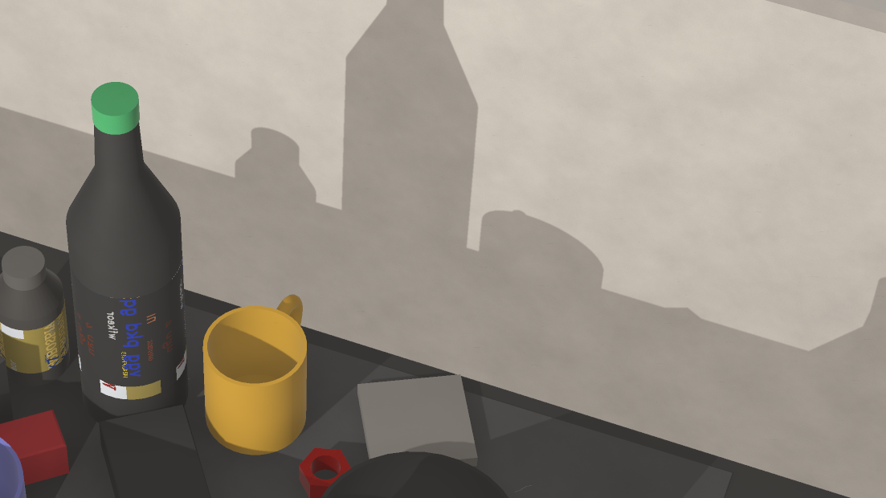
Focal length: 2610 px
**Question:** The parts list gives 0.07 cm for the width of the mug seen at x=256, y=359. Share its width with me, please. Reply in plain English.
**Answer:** 0.07 cm can't be right. It looks like about 0.07 meters.

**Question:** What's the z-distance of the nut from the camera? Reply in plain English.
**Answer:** Approximately 1.83 meters.

